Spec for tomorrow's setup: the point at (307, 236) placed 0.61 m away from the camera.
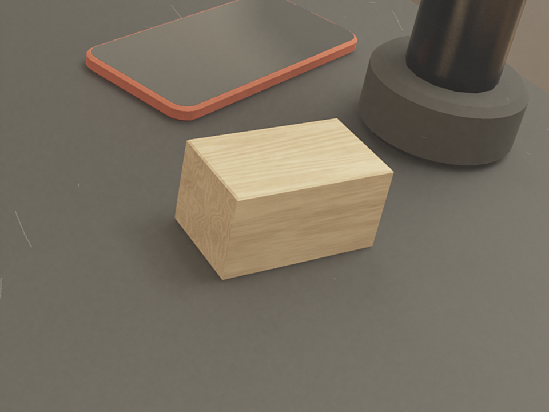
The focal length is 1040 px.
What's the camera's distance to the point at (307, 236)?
The depth is 0.426 m.
